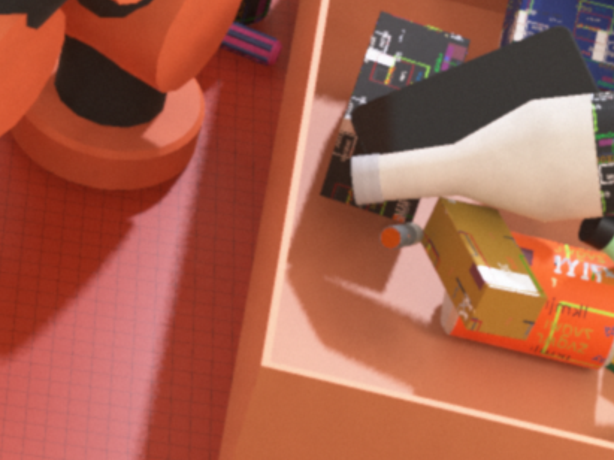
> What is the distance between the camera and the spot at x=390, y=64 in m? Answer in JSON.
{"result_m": 1.83}
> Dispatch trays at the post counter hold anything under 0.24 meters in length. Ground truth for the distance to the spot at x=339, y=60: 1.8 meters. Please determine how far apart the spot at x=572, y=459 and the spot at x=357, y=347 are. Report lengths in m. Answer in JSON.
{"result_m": 0.26}
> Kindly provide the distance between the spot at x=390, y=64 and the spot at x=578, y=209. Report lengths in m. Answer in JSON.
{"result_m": 0.22}
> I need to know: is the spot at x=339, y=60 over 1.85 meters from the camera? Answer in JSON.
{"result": false}
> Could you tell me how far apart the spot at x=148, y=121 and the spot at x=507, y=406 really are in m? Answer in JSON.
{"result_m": 0.29}
